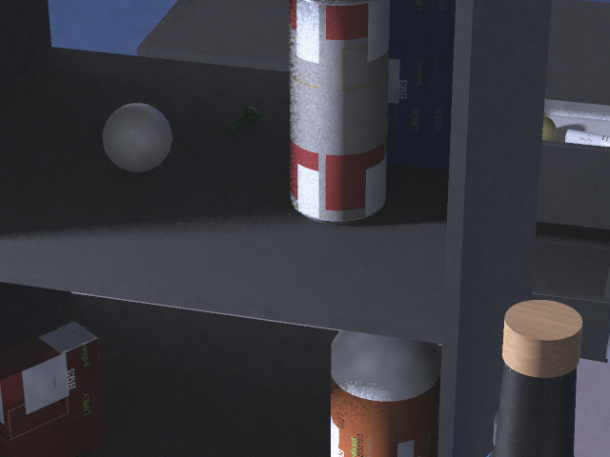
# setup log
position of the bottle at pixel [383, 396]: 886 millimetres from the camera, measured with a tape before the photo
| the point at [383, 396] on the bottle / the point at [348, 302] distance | 105 millimetres |
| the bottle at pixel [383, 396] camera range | 886 millimetres |
